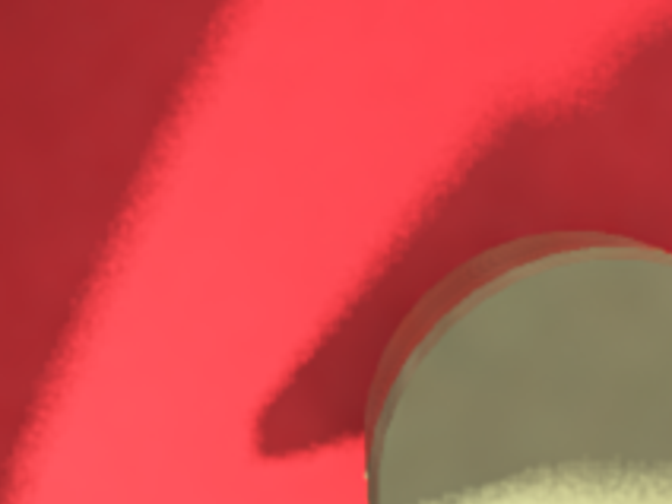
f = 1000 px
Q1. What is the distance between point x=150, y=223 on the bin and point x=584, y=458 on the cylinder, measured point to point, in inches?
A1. About 2.4 in apart.

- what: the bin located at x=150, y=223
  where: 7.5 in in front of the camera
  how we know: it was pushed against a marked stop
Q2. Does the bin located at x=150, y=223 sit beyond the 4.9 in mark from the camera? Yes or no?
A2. yes

